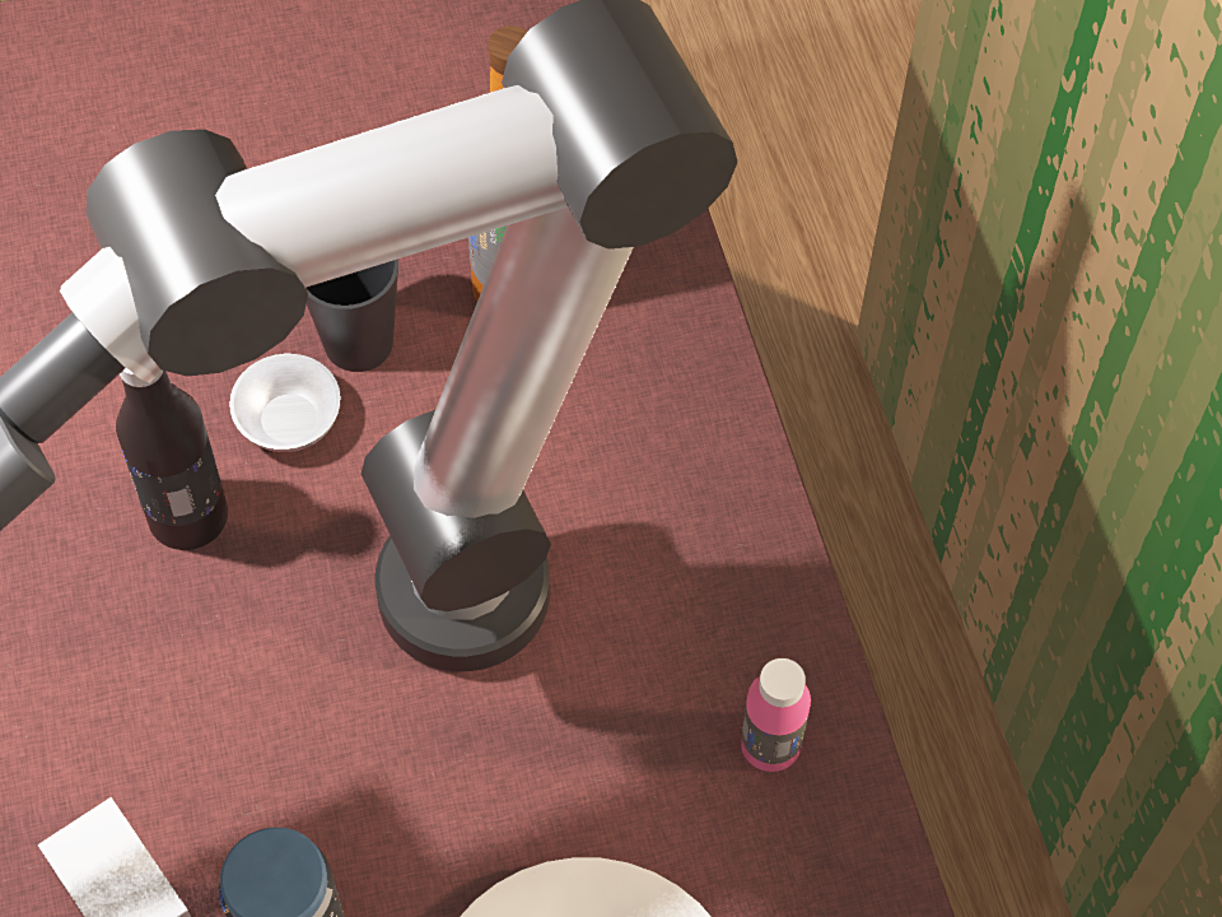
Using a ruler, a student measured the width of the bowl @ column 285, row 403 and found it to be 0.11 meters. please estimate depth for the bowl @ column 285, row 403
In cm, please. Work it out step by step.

True span: about 11.0 cm, as given
Opposite edges: (231, 403), (339, 403)
Span in the image = 339 - 231 = 108 px
Focal length: about 2400 px
Distance = focal length * true span / span in the image = 2400 * 11.0 / 108 = 244.4 cm
